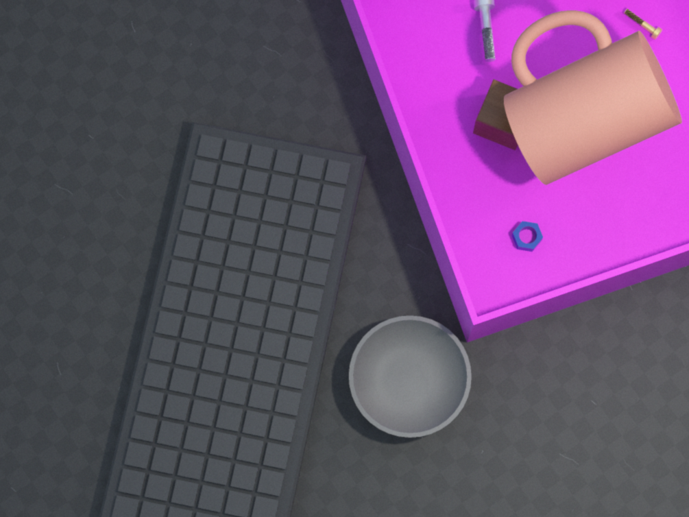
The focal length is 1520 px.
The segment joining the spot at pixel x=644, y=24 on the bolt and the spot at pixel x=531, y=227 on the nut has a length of 17.8 centimeters.
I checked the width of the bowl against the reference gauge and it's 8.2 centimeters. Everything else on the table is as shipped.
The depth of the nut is 105.4 centimeters.
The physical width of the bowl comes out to 8.2 centimeters.
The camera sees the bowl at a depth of 104 centimeters.
